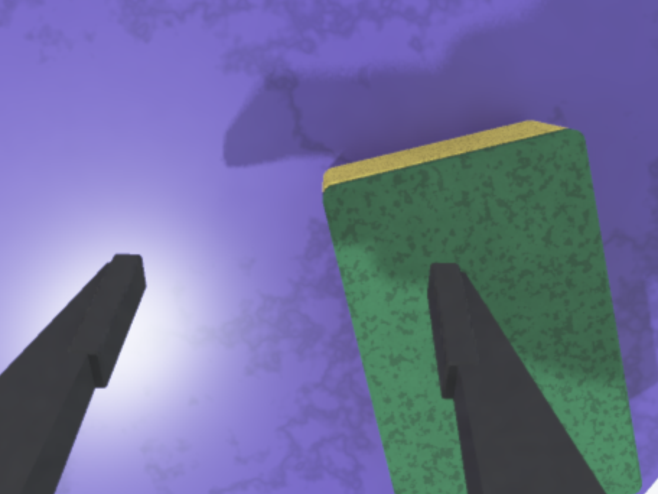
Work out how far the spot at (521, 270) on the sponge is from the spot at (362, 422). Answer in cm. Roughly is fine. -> 8
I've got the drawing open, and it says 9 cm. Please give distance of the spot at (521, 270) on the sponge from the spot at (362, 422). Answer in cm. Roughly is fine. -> 9
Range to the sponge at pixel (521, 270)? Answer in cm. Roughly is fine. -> 19
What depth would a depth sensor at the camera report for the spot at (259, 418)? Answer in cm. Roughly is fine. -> 25
